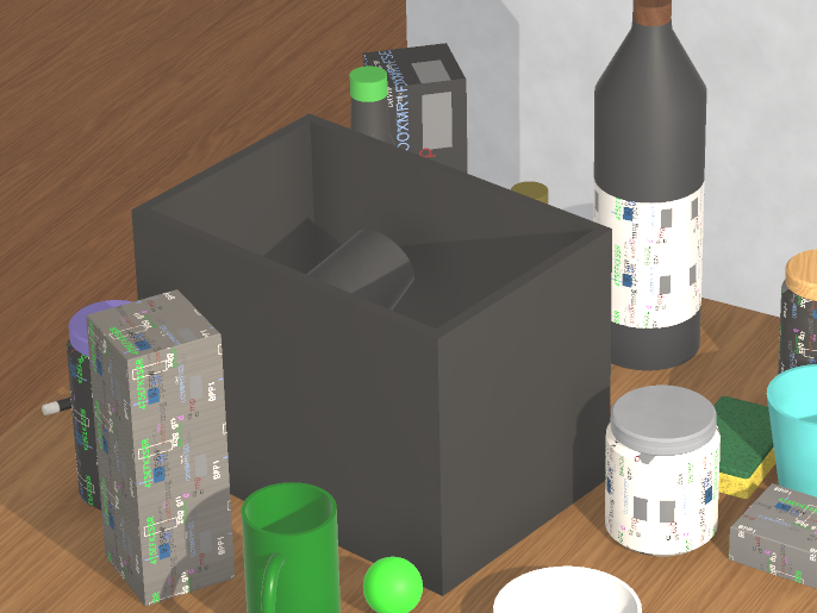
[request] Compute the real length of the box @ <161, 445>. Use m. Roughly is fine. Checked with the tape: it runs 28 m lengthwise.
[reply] I think there's been a mix-up: it looks like 0.2 m, not 28 m.
